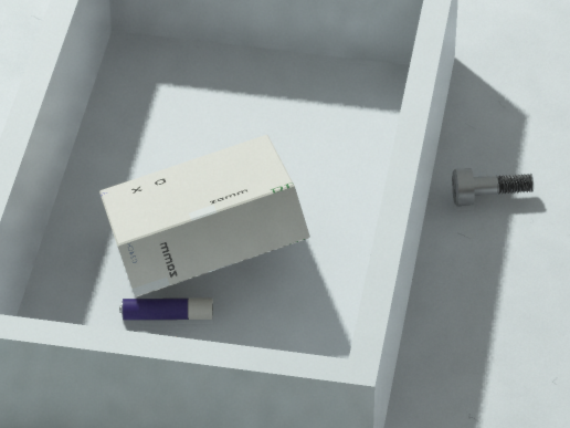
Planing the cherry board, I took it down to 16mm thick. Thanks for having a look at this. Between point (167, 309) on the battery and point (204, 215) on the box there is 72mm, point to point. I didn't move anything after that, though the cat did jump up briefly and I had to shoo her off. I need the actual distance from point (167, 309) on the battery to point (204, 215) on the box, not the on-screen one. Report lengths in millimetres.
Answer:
72mm.
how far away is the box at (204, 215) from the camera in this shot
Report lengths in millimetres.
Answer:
Roughly 1500mm.
